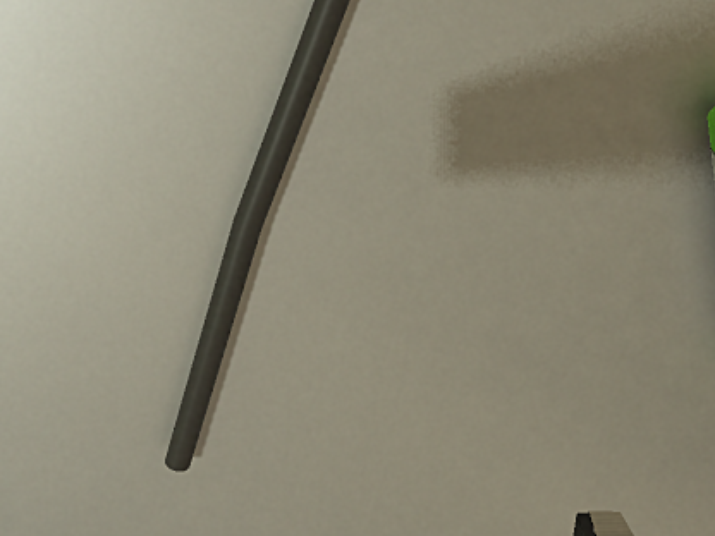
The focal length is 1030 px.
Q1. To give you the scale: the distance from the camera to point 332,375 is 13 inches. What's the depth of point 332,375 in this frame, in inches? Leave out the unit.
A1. 13

